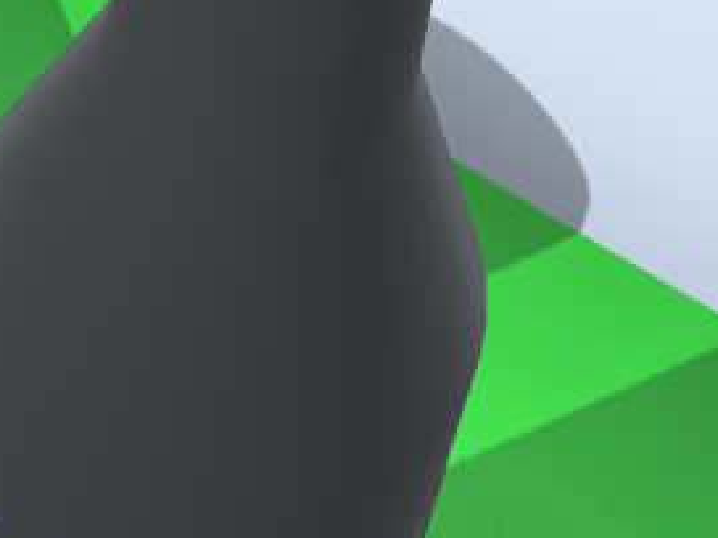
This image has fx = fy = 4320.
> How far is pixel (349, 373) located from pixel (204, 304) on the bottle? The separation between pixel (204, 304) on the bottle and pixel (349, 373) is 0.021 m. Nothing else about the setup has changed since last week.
0.021 m
